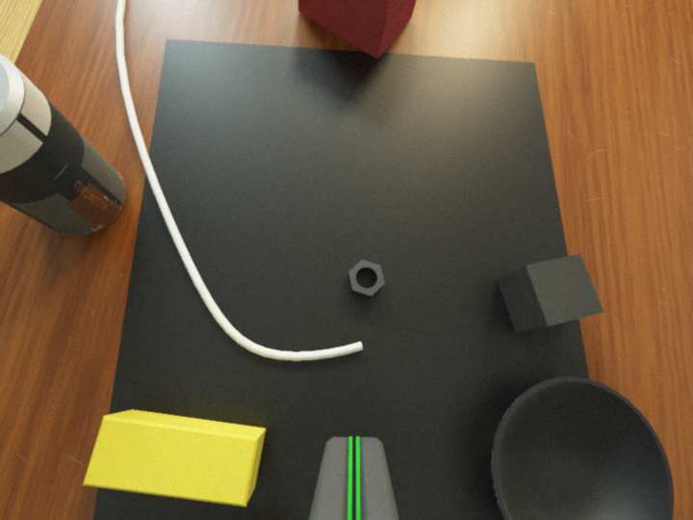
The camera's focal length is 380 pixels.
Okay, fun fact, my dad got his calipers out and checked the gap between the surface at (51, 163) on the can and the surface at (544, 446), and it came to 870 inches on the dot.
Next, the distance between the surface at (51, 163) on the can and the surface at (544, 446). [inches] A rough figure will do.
It looks closer to 15 inches, so I'd double-check that 870 inches.
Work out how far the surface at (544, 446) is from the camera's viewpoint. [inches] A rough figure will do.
11 inches
